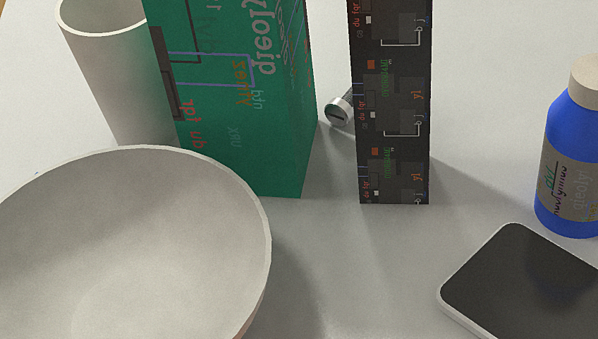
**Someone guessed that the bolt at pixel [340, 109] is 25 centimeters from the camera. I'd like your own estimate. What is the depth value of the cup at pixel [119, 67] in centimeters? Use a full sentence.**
Along the camera's viewing axis, the cup at pixel [119, 67] is 51 centimeters out.

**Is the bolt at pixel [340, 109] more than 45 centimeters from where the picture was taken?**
Yep

